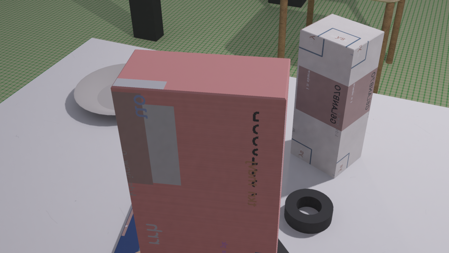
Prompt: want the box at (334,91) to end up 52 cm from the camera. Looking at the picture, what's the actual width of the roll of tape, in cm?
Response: 5.9

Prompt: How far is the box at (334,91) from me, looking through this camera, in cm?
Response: 62.7

